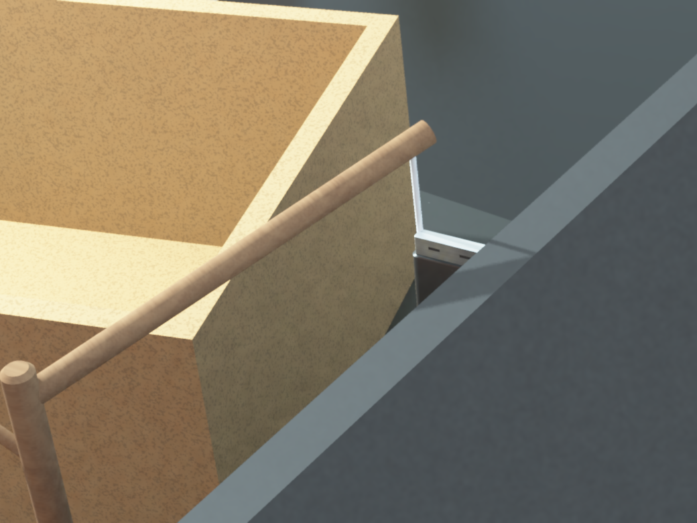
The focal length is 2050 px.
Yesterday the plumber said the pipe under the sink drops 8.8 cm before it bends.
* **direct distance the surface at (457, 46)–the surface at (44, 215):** 159.8 cm.
